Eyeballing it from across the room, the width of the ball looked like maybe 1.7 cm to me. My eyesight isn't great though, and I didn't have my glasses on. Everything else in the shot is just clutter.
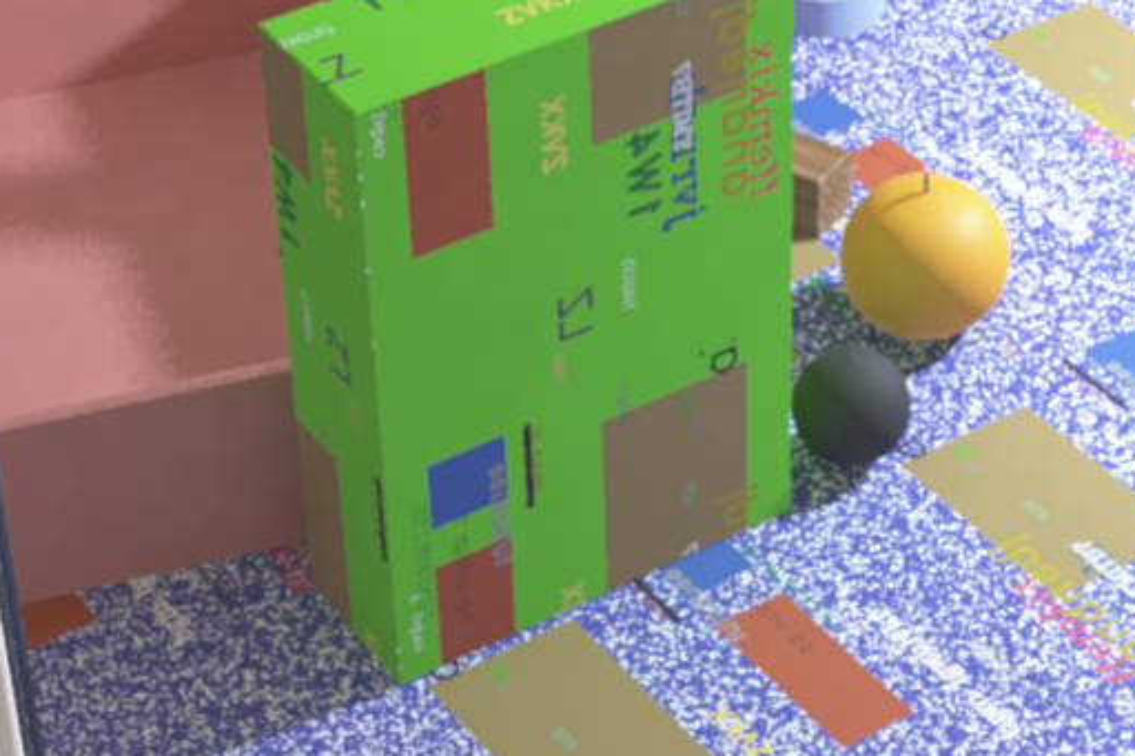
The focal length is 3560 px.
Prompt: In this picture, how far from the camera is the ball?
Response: about 124 cm

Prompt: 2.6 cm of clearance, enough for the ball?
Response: no

